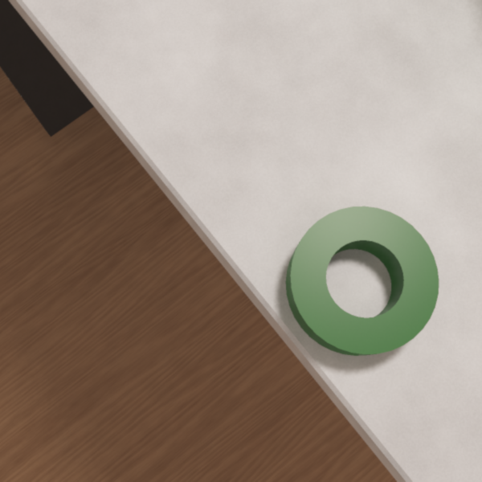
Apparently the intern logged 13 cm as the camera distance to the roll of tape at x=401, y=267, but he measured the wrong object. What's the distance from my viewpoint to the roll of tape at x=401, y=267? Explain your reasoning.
Physical span ~ 6.3 cm
Opposite edges: (286, 281), (439, 281)
Span in pixels = 439 - 286 = 153 px
Focal length ~ 620 px
Depth = focal length * physical span / span in pixels = 620 * 6.3 / 153 = 25.5 cm
